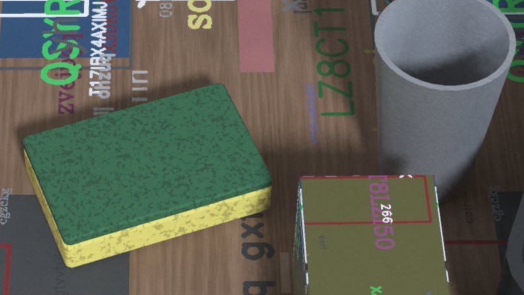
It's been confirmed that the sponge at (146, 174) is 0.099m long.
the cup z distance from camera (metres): 0.806
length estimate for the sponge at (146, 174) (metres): 0.099
